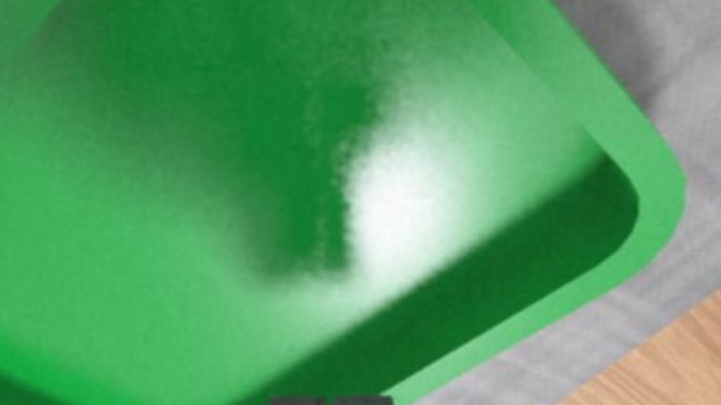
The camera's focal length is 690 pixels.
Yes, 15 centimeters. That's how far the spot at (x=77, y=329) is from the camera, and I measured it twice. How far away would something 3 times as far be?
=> 45 centimeters.
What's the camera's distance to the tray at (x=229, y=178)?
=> 13 centimeters.
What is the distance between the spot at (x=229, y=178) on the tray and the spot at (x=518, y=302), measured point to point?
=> 6 centimeters.
